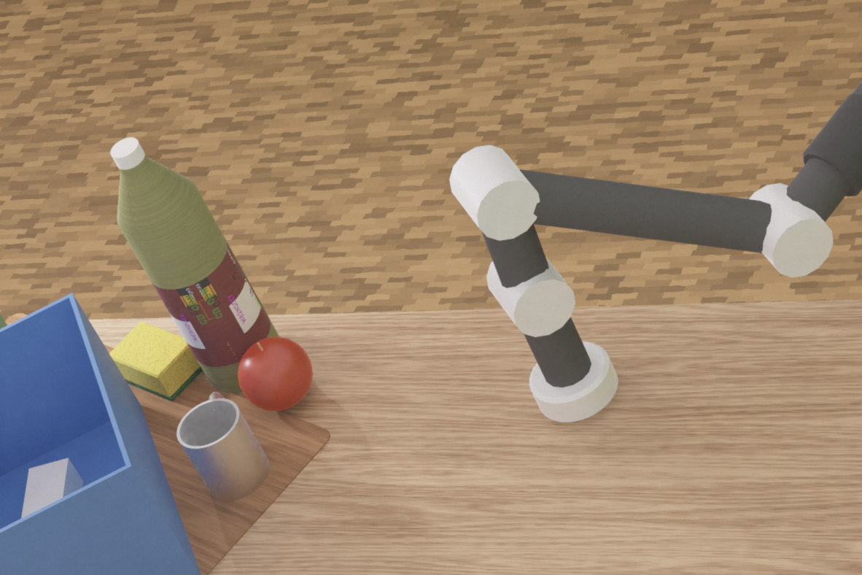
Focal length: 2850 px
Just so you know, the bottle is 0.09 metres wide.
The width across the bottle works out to 0.09 metres.
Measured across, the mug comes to 0.07 metres.
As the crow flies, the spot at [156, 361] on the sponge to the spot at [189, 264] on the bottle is 0.19 metres.
